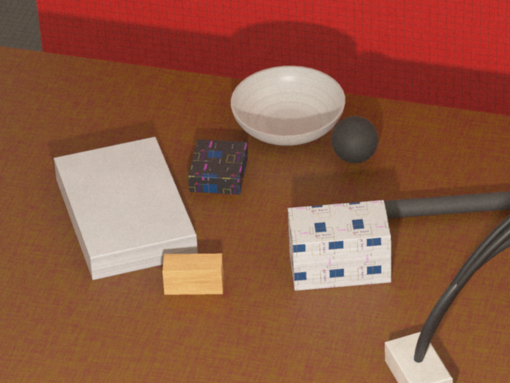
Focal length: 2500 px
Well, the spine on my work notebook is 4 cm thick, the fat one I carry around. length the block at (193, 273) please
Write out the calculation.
Depth ≈ 330.5 cm
Edge pixels: (163, 274), (223, 274)
Span in pixels = 223 - 163 = 60 px
Physical span = depth · span in pixels / focal length = 330.5 · 60 / 2500 = 7.9 cm
